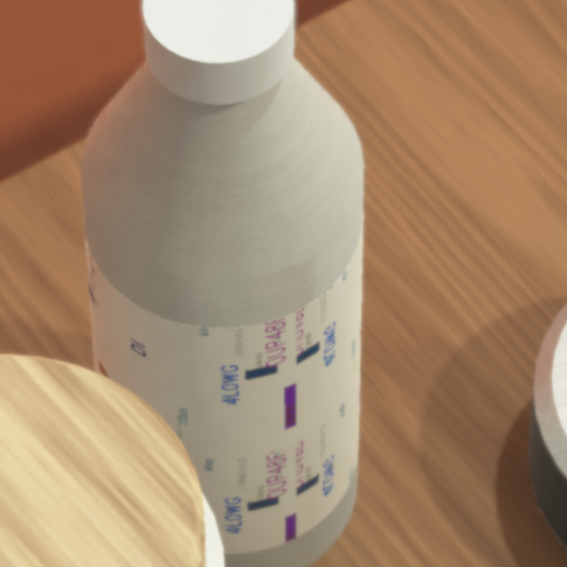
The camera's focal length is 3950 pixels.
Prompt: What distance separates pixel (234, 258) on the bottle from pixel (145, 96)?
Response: The distance is about 38 mm.

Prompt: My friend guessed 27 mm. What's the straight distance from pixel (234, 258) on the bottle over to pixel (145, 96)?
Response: approx 38 mm

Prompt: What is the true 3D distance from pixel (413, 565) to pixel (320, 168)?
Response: roughly 134 mm

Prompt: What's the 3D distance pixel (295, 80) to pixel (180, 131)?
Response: 26 mm or so.

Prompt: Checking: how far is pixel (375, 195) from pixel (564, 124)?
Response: Around 52 mm.

